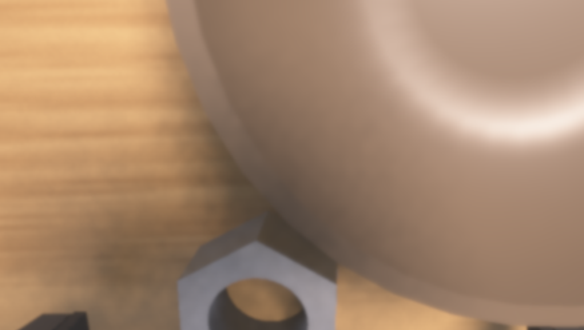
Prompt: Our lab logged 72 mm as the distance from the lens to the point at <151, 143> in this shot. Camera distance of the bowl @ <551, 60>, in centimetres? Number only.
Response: 6

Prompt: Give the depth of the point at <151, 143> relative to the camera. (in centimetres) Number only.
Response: 7.2

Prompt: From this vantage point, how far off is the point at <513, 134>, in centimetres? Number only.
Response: 6.2

